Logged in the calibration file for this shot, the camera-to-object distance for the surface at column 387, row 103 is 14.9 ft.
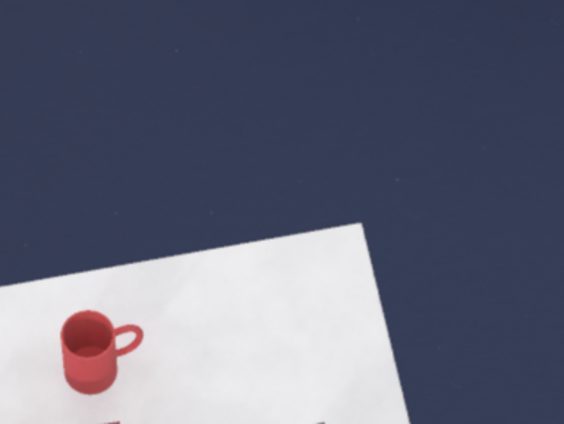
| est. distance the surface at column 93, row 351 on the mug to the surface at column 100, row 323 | 0.2 ft |
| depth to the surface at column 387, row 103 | 14.9 ft |
